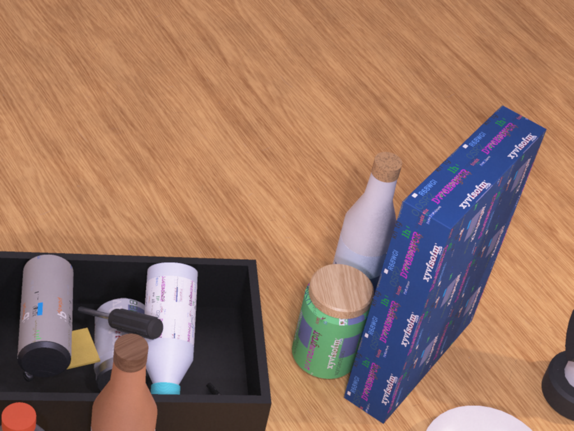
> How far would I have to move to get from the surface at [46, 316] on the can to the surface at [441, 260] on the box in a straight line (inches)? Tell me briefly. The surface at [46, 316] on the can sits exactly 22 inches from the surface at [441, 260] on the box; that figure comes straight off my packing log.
That's given as 22 inches.
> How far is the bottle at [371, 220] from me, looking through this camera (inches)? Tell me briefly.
The camera is 73.7 inches from the bottle at [371, 220].
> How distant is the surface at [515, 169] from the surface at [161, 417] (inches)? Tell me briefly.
23.9 inches
